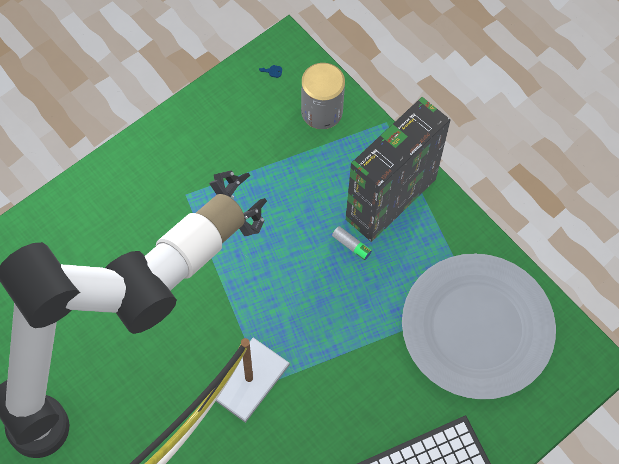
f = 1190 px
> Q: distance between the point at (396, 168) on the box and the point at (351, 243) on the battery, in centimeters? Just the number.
21
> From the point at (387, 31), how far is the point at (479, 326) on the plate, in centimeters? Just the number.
141
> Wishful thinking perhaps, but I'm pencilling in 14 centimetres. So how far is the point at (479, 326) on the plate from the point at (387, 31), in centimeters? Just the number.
141
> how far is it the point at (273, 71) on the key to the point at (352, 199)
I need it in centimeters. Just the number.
34
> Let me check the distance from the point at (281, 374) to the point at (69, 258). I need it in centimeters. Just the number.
41
